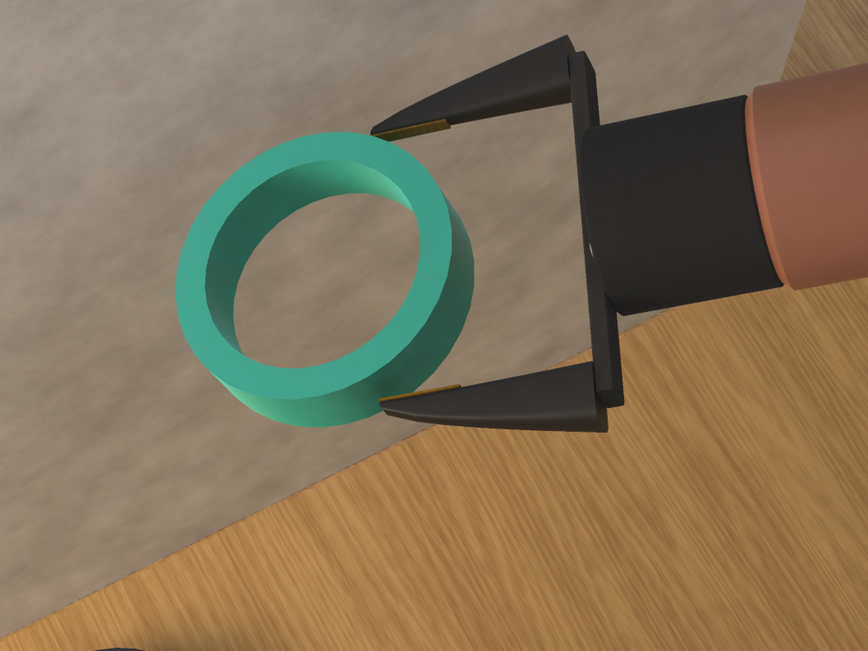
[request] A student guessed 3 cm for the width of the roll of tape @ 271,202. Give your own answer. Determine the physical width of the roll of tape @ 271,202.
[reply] 9.6 cm.
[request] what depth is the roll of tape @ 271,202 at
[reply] 77.4 cm.
